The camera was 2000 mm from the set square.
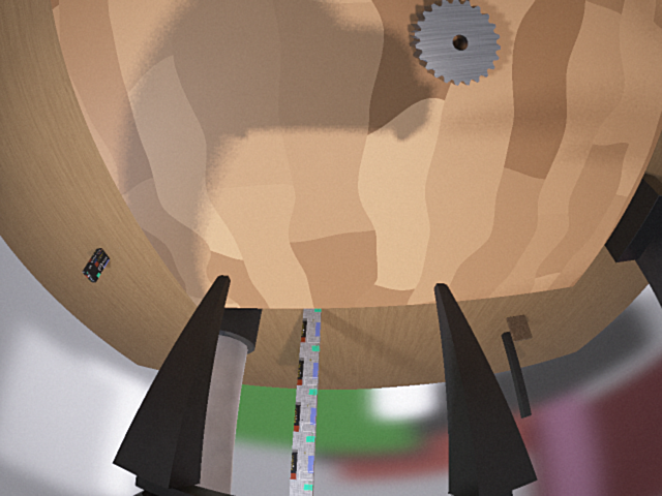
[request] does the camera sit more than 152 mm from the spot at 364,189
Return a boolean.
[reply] True
